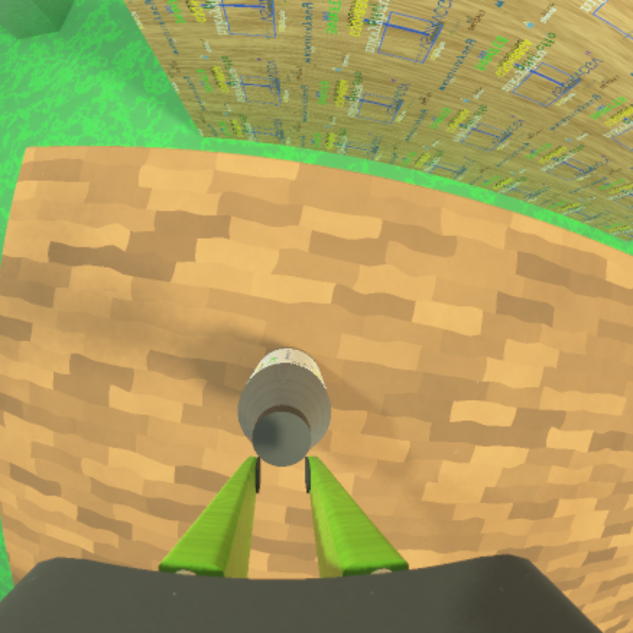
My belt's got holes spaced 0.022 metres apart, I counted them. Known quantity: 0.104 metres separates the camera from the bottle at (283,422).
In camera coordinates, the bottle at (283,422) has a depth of 0.104 metres.
